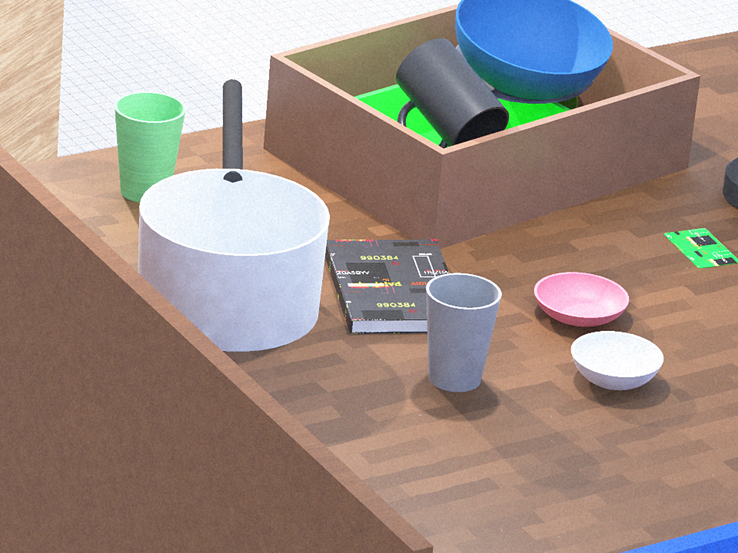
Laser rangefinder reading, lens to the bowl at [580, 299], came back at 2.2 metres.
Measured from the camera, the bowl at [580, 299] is 2.2 metres away.
